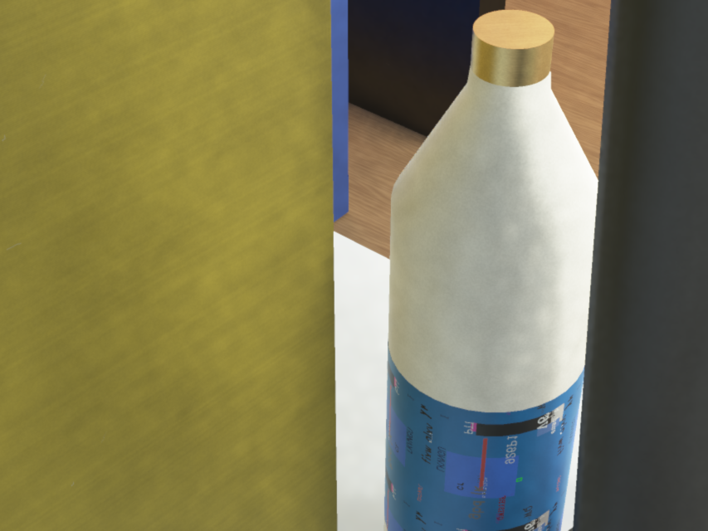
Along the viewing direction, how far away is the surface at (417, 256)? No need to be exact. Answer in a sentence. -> I'd estimate 0.52 meters.
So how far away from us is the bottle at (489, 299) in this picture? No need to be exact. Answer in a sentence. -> The bottle at (489, 299) sits about 0.51 meters away.
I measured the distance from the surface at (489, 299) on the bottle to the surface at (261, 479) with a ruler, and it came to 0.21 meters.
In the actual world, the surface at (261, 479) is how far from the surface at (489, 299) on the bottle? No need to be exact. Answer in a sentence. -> The stated value is 0.21 meters.
